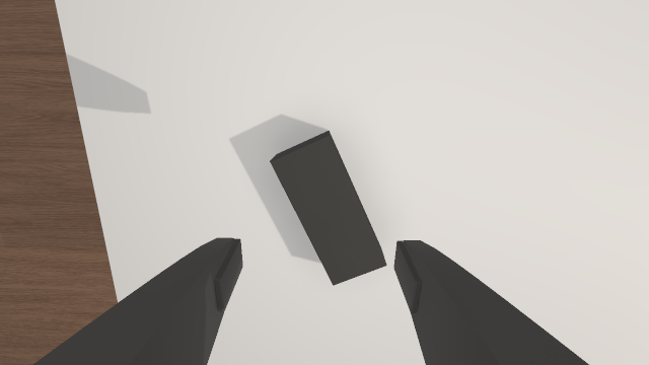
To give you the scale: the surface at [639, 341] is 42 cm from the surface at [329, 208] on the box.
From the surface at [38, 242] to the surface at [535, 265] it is 170.6 cm.
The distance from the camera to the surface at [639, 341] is 36.1 cm.
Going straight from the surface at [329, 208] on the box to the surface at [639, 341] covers 42 cm.
